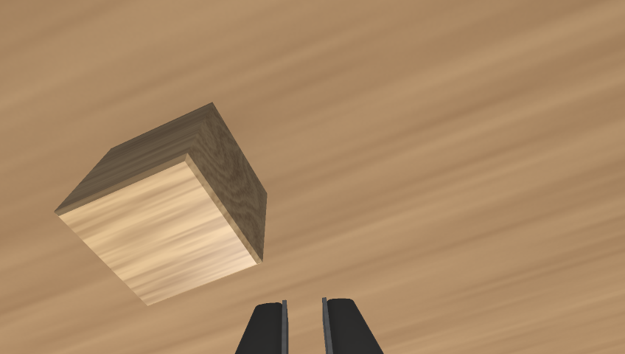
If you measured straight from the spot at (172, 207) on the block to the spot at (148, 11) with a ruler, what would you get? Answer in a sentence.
The straight-line distance between the spot at (172, 207) on the block and the spot at (148, 11) is 3.8 centimetres.
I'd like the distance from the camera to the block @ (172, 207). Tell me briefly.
The block @ (172, 207) is at a depth of 6.2 centimetres.
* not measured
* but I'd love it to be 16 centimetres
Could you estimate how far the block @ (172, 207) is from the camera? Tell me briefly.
Measured from the camera, the block @ (172, 207) is 6.2 centimetres away.
